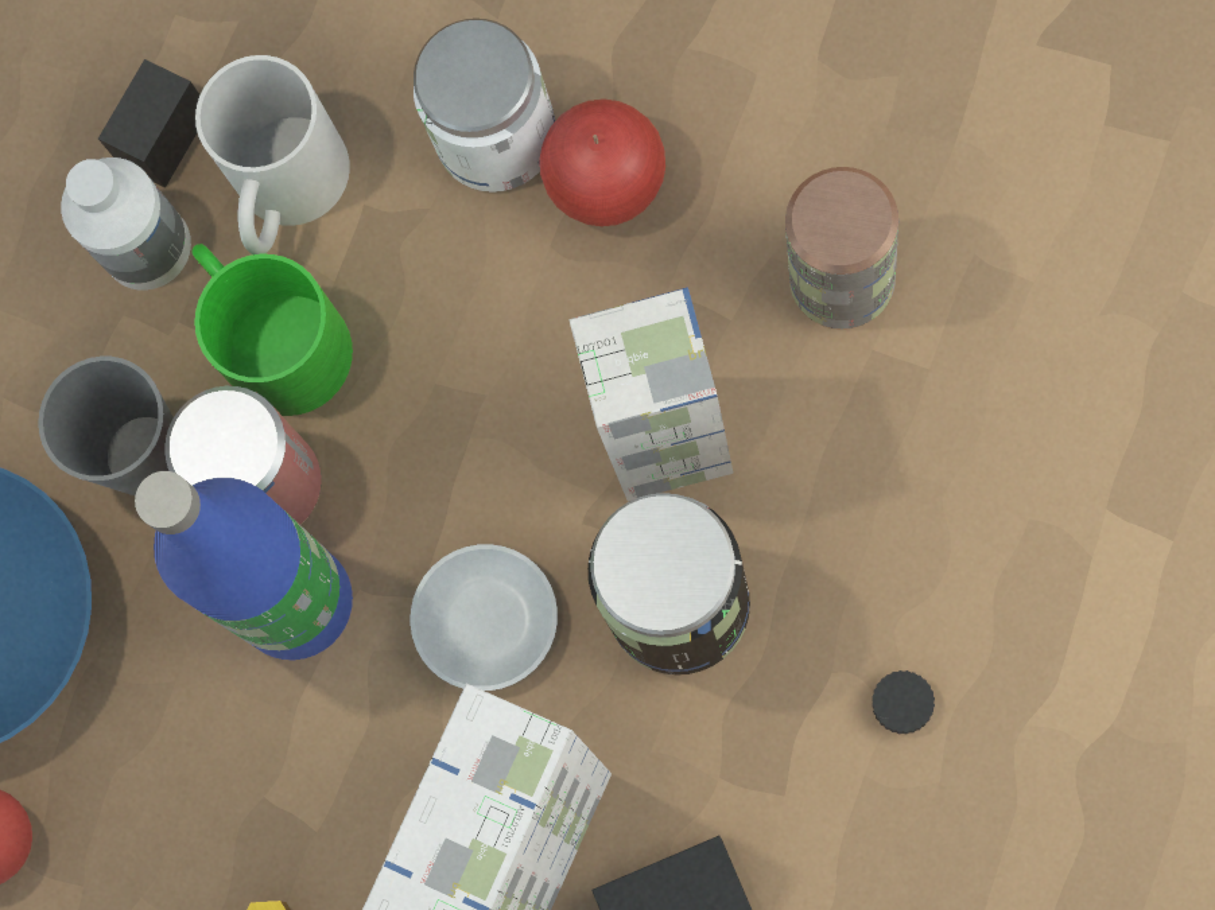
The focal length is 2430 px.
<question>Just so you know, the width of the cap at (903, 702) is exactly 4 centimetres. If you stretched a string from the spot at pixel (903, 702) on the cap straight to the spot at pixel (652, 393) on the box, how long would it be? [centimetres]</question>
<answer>29 centimetres.</answer>
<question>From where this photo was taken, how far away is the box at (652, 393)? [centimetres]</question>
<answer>145 centimetres.</answer>
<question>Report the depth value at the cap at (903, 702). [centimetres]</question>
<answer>159 centimetres.</answer>
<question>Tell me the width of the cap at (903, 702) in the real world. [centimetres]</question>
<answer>4 centimetres.</answer>
